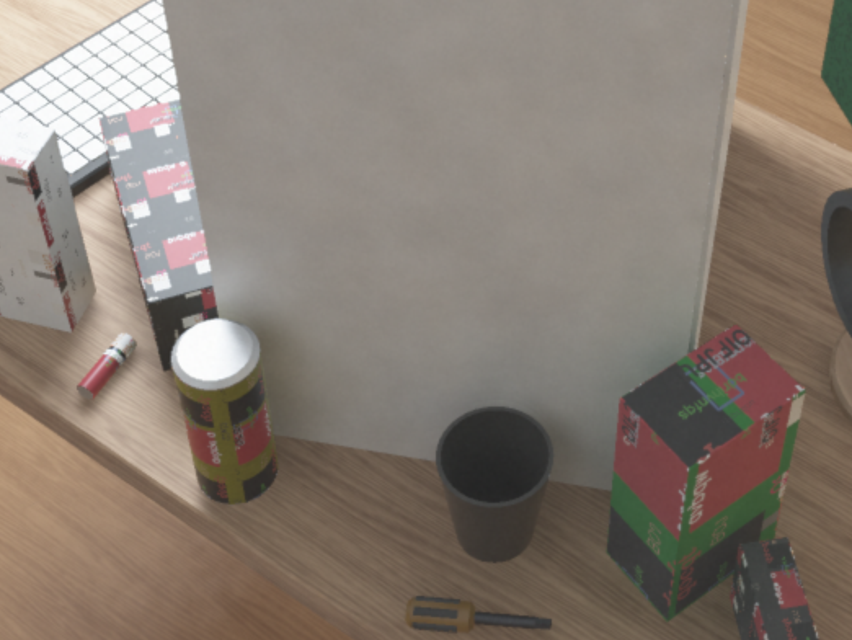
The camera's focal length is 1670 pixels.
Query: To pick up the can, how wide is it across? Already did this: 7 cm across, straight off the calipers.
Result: 7 cm
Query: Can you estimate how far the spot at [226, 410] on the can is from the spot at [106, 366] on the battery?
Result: approximately 24 cm
